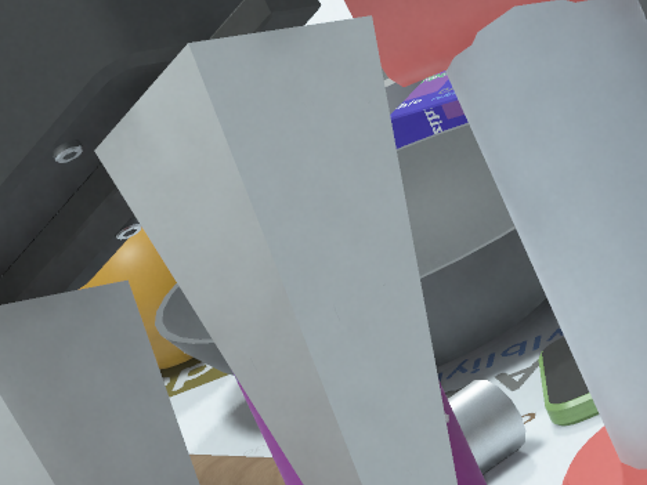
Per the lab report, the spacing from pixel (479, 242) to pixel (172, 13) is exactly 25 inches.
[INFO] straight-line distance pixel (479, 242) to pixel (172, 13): 25 inches
